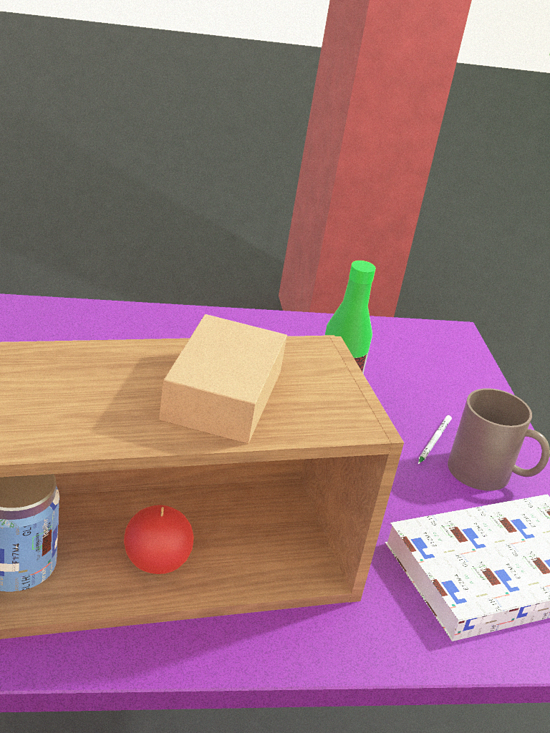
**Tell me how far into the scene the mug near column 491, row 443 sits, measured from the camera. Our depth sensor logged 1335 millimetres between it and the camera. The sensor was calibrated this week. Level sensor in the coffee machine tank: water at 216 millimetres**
1335 millimetres.

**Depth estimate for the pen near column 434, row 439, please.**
1446 millimetres.

